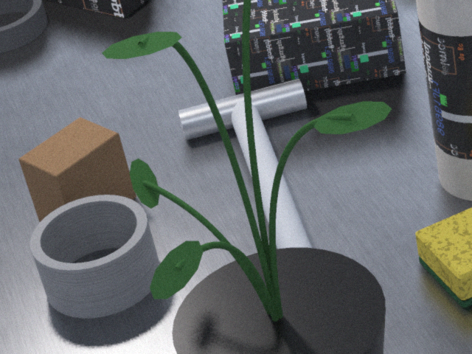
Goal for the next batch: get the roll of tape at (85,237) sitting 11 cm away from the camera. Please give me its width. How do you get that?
Depth ~ 110.3 cm
Edge pixels: (40, 275), (152, 238)
Size in pixels = sqrt((152 - 40)**2 + (275 - 238)**2) = 118 px
Focal length ~ 1450 px
Physical size = depth * size in pixels / focal length = 110.3 * 118 / 1450 = 9.0 cm
